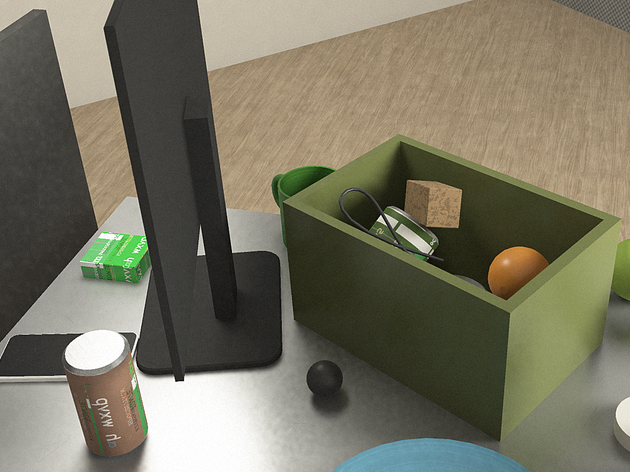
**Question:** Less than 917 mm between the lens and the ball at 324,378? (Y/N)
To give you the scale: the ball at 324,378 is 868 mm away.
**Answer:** Y

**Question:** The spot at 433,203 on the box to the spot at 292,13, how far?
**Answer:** approx. 2892 mm

